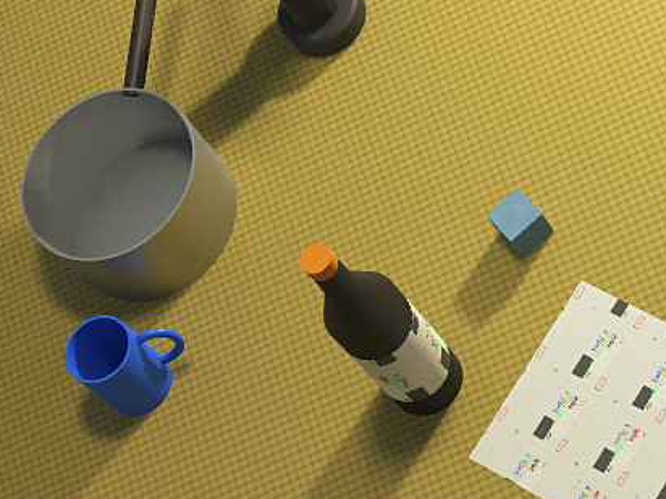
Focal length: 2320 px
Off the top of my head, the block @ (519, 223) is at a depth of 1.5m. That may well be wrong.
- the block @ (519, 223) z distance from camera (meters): 2.3
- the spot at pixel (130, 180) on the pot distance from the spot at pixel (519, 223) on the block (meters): 0.48
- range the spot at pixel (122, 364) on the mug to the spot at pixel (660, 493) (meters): 0.56
